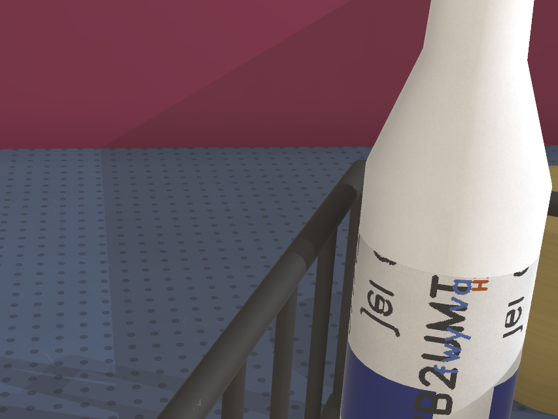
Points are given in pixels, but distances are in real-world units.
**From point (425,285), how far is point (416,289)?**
About 0.4 cm.

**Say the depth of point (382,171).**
Maybe 30.8 cm.

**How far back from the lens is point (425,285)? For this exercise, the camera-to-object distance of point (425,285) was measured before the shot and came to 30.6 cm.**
That's given as 30.6 cm.

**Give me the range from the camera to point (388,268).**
The camera is 31.2 cm from point (388,268).

